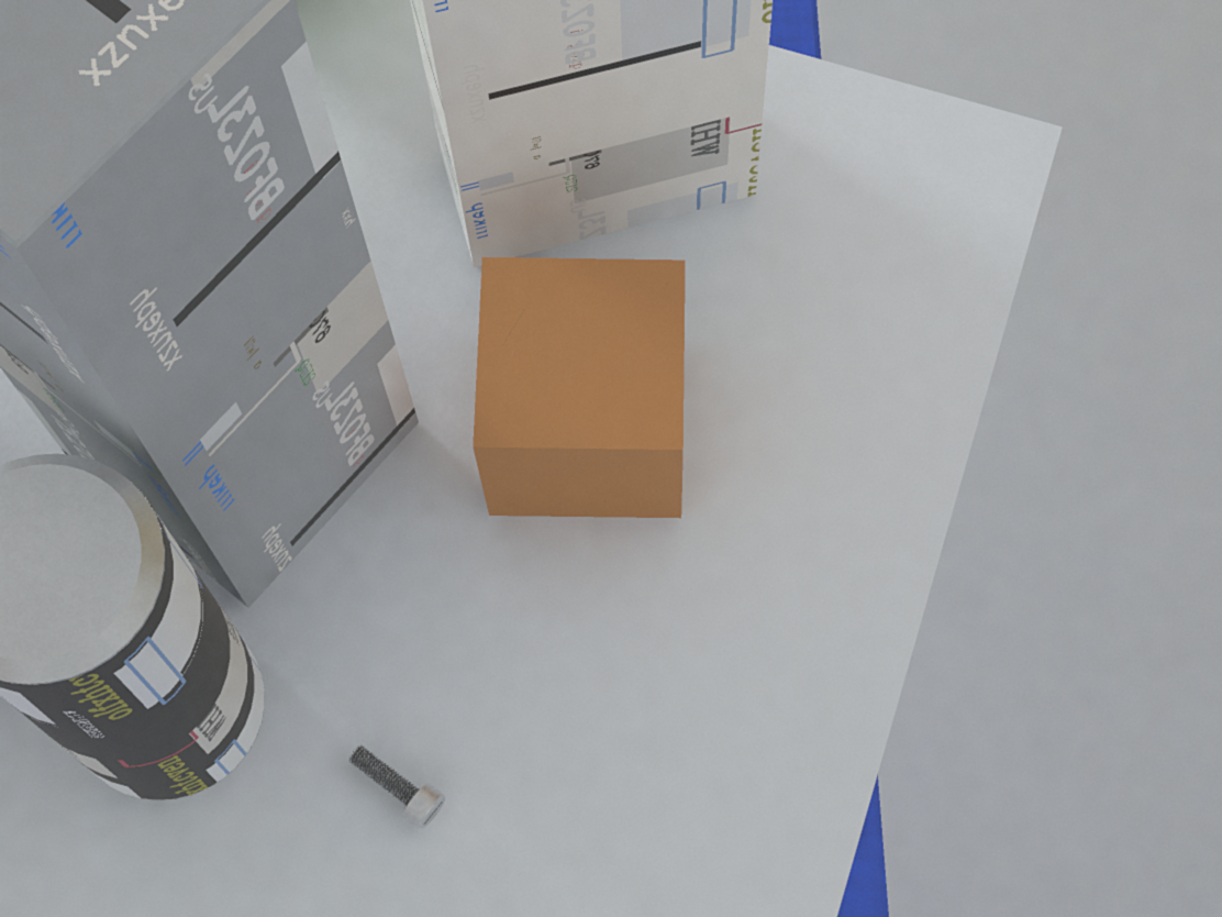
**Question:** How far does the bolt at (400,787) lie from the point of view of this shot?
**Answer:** ~572 millimetres

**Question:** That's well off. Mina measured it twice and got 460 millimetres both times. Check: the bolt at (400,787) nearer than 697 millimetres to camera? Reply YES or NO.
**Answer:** YES

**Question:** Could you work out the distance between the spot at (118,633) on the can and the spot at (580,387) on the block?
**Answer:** ~122 millimetres

